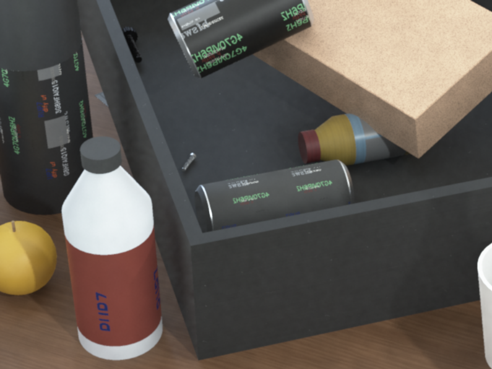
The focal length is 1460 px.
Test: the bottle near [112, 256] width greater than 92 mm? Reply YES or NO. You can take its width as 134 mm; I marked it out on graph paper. YES
